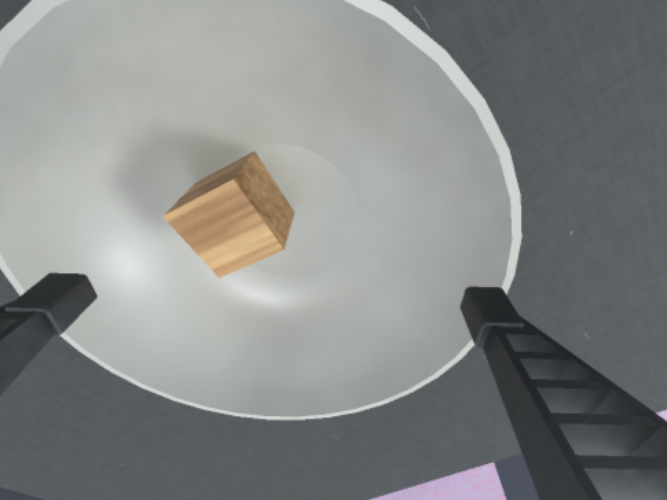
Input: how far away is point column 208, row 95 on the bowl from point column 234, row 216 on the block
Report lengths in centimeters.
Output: My estimate is 4.6 cm.
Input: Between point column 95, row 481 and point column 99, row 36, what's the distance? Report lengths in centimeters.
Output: My estimate is 43.7 cm.
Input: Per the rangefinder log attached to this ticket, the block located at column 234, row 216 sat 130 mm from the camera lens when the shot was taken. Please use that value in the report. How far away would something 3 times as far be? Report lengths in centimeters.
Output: It works out to 39 cm.
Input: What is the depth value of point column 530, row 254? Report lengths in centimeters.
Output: That's 18.1 cm.
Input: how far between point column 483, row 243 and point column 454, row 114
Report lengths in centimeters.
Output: Straight line: 5.2 cm.
